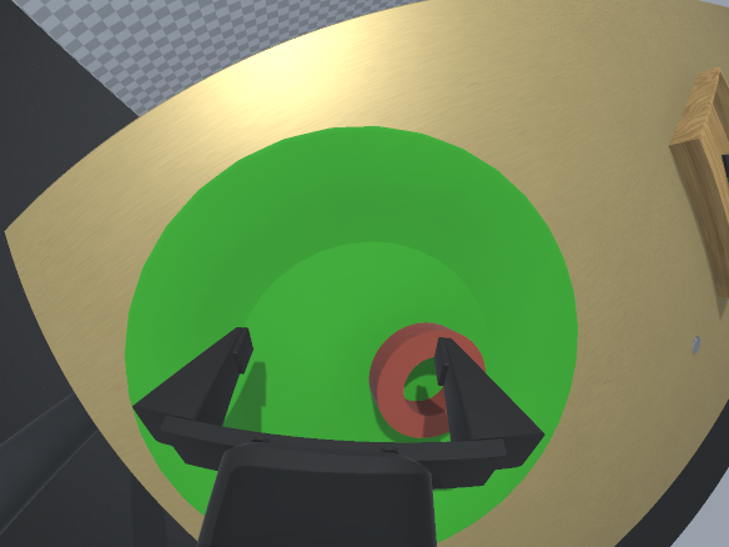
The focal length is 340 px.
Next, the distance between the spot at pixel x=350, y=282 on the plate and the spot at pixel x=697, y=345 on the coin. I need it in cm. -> about 39.4 centimetres
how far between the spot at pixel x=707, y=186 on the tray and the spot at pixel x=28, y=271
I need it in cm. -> about 54.4 centimetres
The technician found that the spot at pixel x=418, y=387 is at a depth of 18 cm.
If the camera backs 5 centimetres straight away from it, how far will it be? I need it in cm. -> 23 centimetres
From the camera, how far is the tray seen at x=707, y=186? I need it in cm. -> about 20.7 centimetres
